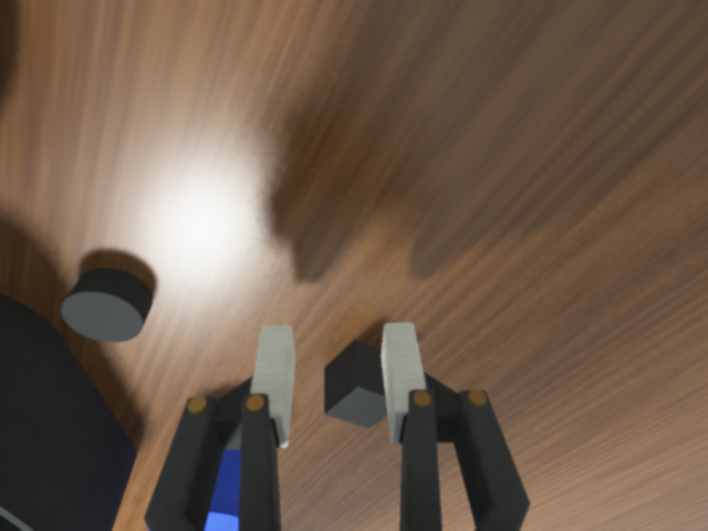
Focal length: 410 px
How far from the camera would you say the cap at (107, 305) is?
about 0.137 meters

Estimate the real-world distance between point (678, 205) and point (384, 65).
about 0.112 meters

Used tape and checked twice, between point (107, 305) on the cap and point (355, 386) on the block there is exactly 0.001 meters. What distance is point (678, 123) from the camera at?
about 0.121 meters

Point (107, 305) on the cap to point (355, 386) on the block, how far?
Roughly 0.091 meters. The 0.001 meters figure must have the wrong number or unit.

